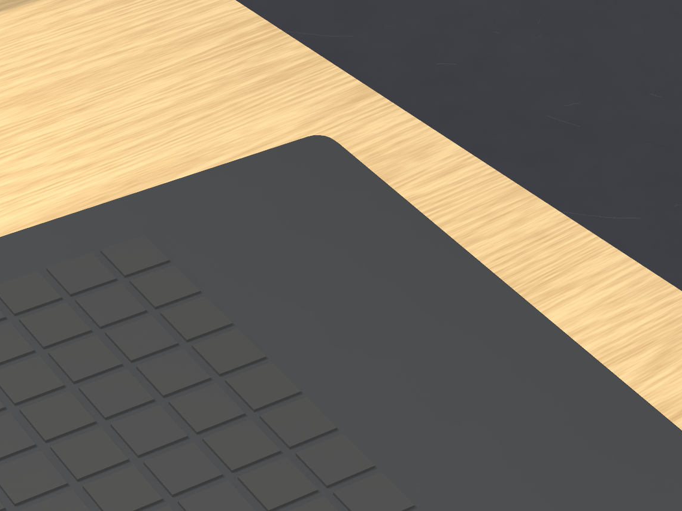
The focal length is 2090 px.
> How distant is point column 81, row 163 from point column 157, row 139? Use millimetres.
30
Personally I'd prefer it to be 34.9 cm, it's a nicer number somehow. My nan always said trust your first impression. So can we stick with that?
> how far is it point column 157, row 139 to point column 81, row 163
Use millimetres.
30
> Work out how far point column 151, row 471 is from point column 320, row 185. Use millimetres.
152
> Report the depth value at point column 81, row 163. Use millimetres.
729
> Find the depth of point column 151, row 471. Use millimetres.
578
